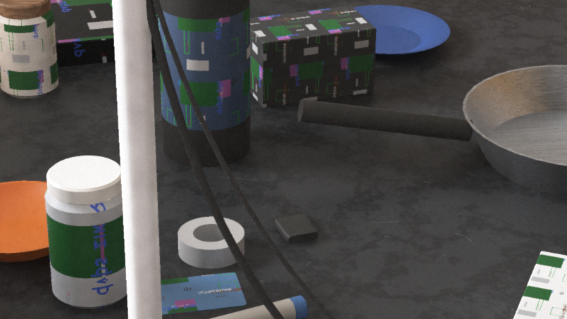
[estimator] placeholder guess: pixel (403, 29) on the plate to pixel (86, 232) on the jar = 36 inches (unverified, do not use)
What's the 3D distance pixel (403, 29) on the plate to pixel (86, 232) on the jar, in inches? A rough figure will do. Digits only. 27
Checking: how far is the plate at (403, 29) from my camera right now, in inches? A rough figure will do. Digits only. 70
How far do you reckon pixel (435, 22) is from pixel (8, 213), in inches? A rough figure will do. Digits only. 25
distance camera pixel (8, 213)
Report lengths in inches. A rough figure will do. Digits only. 54
